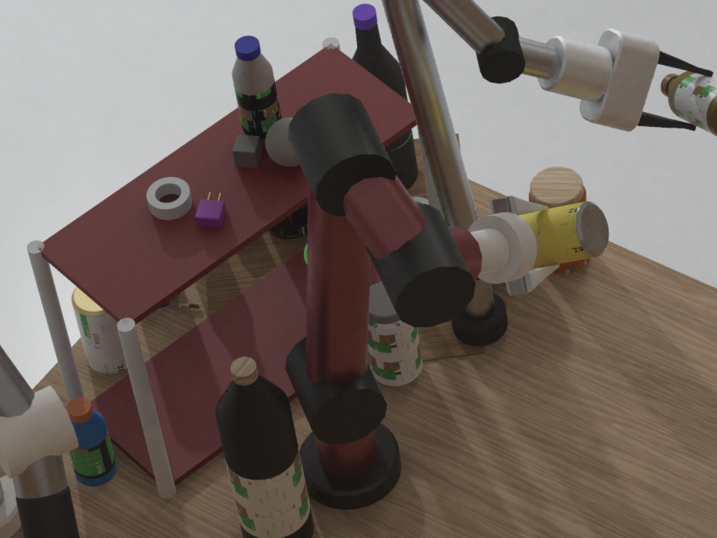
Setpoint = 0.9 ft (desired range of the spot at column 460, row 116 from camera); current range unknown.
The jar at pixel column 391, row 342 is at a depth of 14.6 ft.
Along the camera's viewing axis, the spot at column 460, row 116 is 19.5 ft out.
